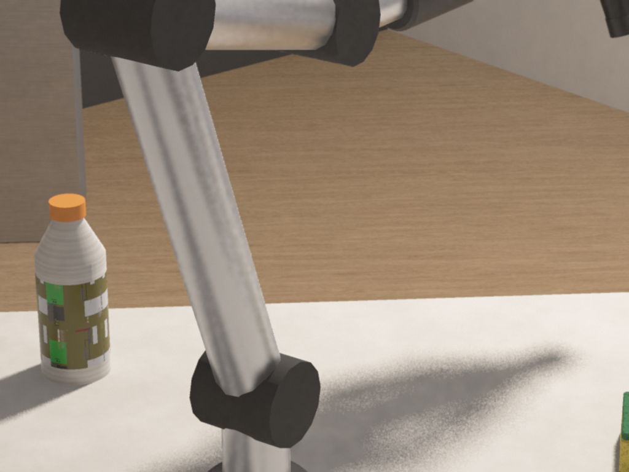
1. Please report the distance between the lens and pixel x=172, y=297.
3.7 m
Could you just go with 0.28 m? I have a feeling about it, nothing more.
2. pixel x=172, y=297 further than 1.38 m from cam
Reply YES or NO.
YES
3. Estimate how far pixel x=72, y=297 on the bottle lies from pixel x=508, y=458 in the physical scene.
0.38 m
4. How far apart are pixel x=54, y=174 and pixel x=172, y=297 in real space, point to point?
0.39 m
